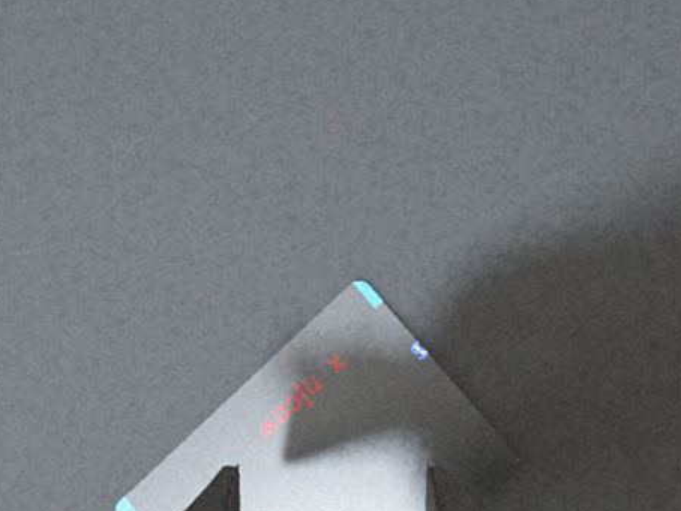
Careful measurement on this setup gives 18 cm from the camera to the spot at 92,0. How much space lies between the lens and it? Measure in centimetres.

18 cm.

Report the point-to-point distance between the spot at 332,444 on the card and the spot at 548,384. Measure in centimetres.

Around 4.1 cm.

